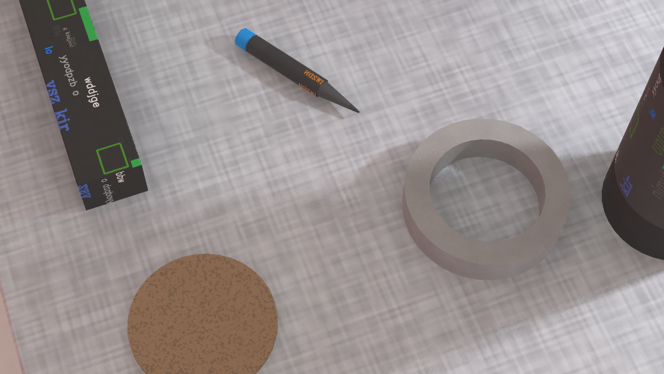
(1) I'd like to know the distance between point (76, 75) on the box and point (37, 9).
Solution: roughly 0.064 meters
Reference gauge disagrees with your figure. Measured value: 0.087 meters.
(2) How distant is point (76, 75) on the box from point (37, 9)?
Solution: According to the information above, 0.087 meters.
